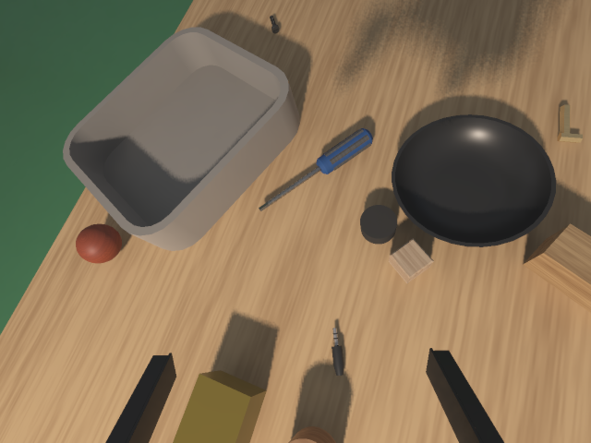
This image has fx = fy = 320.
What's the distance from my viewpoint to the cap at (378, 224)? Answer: That's 0.27 metres.
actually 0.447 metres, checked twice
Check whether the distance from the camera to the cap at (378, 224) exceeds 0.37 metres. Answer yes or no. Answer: yes
